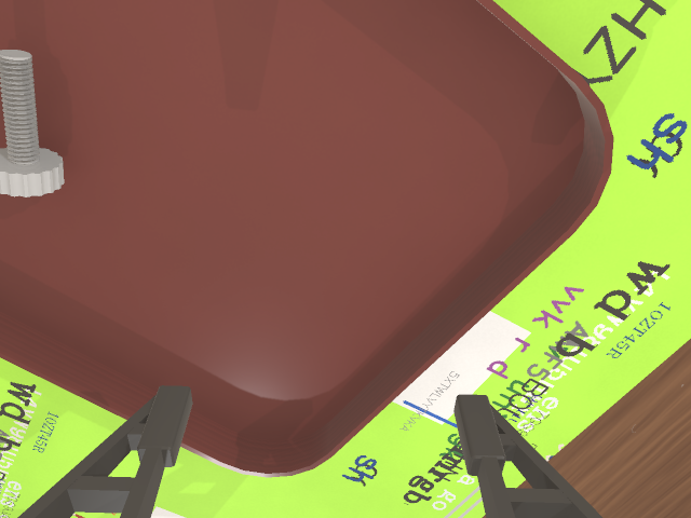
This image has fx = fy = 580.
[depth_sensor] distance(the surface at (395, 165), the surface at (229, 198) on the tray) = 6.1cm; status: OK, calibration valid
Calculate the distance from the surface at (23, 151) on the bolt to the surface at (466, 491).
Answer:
24.9cm.
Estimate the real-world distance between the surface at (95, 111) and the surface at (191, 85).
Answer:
3.5cm.
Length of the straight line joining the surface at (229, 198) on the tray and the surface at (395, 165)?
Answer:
6.1cm.
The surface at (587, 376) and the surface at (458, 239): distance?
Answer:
9.3cm.
